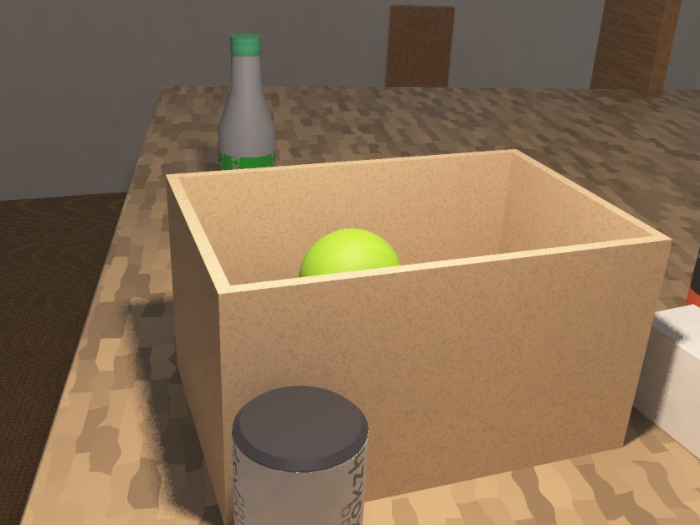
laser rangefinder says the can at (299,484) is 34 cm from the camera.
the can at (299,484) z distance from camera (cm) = 34
